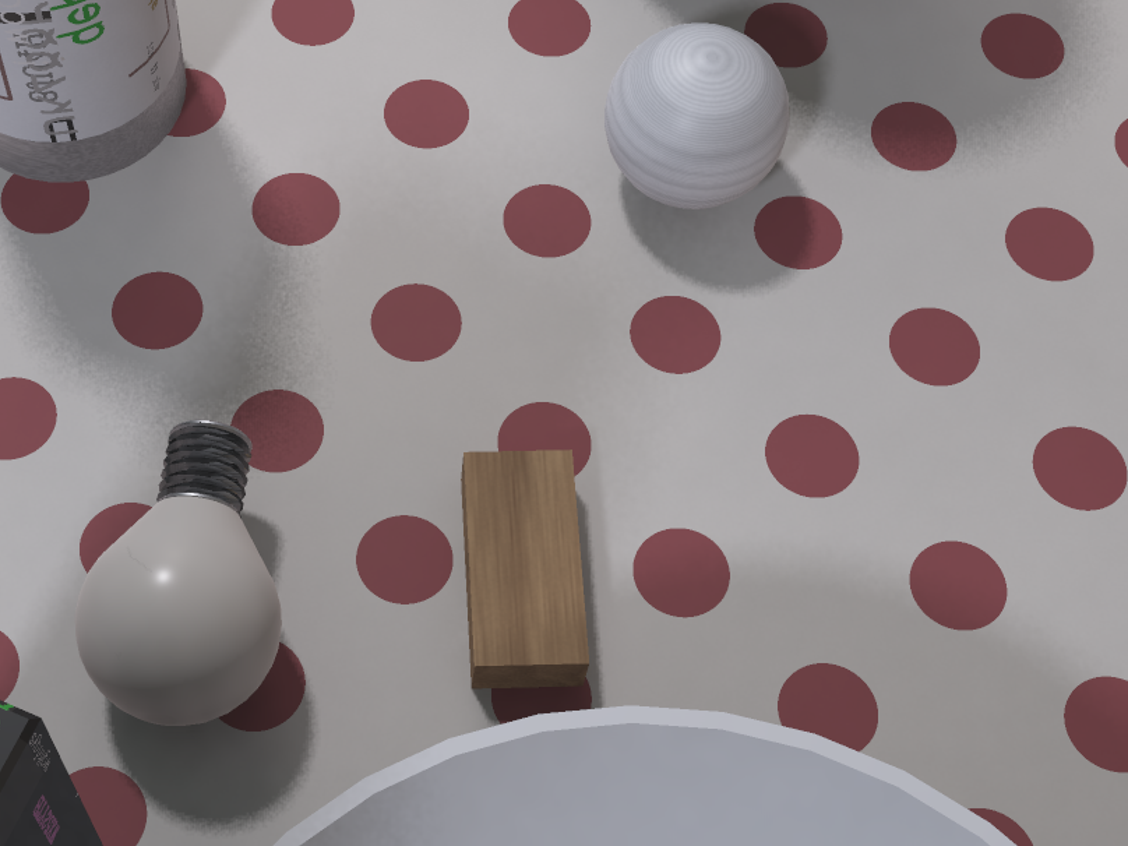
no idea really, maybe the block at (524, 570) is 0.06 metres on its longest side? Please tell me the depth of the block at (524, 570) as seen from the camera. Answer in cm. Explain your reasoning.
Real size ≈ 4.8 cm
Edge pixels: (519, 451), (530, 685)
Size in the image = sqrt((530 - 519)^2 + (685 - 451)^2) = 234 px
Focal length ≈ 1850 px
Distance from the camera = focal length * real size / size in the image = 1850 * 4.8 / 234 = 37.9 cm
